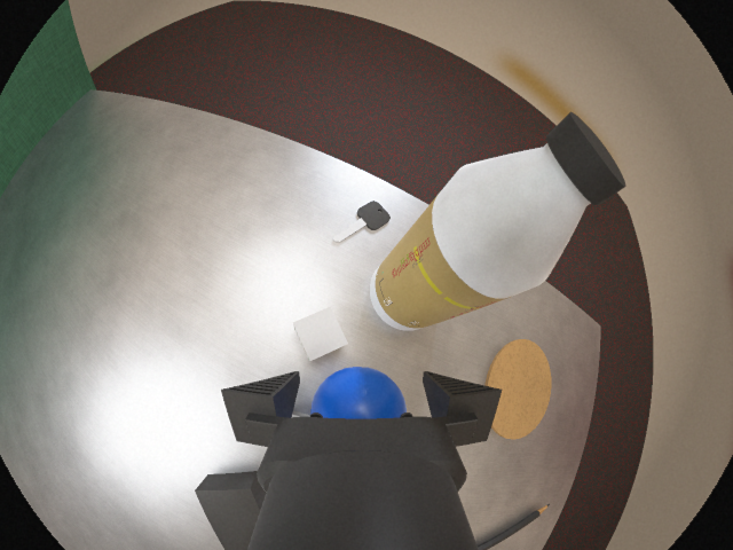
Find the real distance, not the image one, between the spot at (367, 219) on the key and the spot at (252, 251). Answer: 9.8cm
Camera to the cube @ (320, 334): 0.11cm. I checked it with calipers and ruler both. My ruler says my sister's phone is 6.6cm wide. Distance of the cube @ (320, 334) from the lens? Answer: About 15cm, going by the photo. Is 0.11cm a typo?
